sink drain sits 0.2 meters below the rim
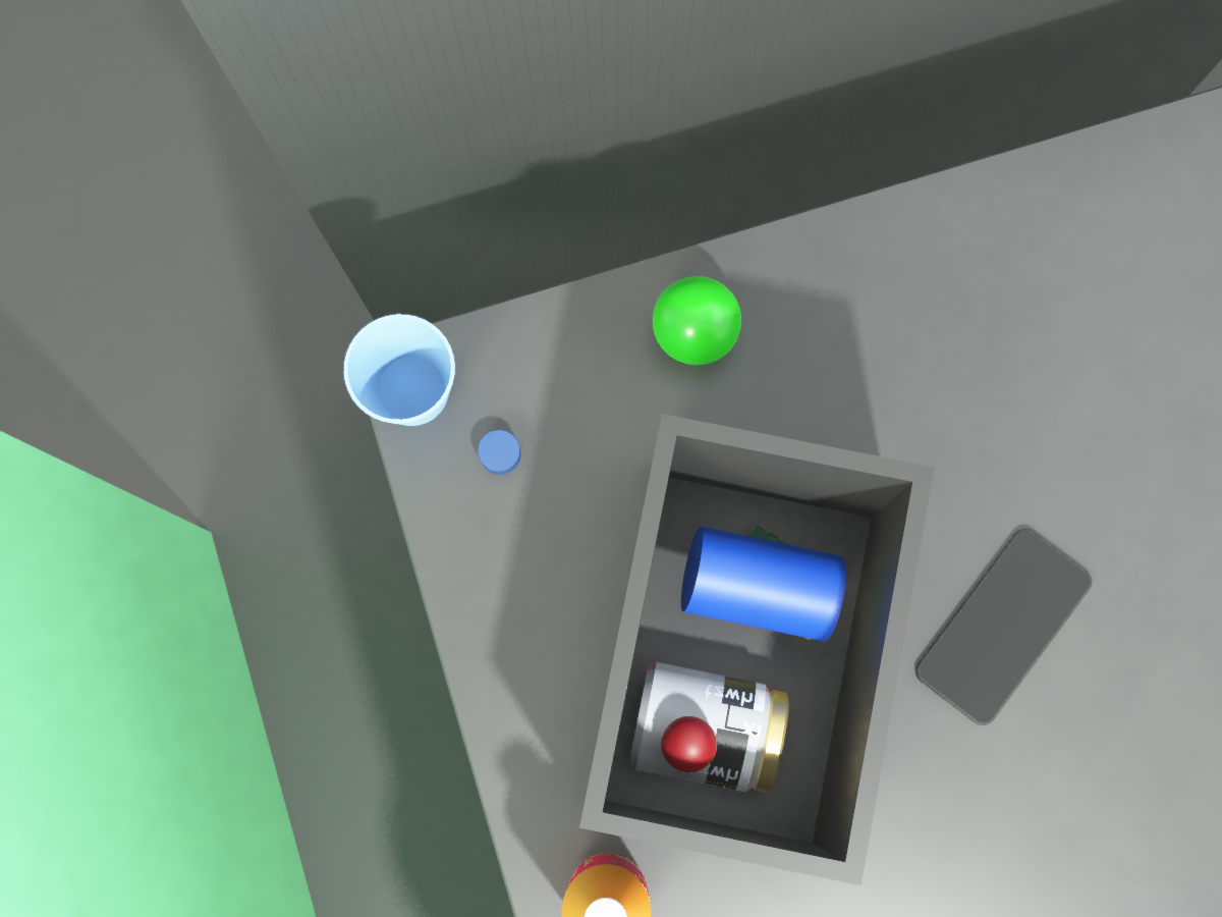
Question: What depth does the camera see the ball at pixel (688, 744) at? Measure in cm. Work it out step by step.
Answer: Physical size ≈ 4.2 cm
Endpoints: (661, 744), (716, 744)
Apparent size = 716 − 661 = 55 px
Focal length ≈ 1780 px
Distance = focal length × physical size ÷ apparent size = 1780 × 4.2 ÷ 55 = 135.9 cm
